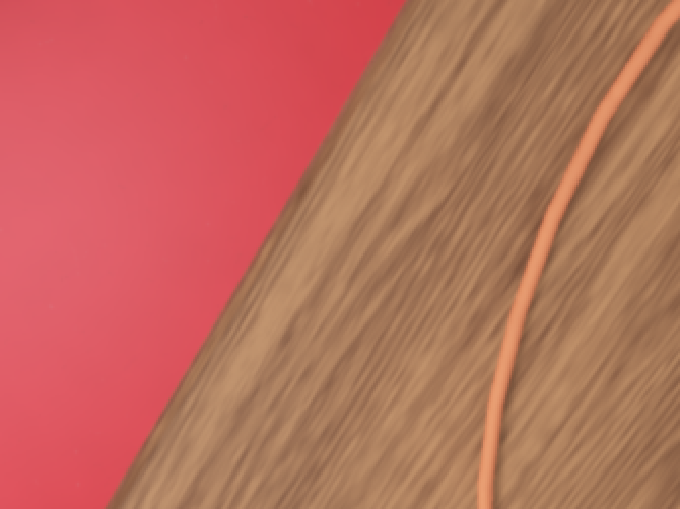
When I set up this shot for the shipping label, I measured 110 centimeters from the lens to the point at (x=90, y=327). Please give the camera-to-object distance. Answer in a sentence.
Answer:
The distance from the camera to the point at (x=90, y=327) is 110 centimeters.
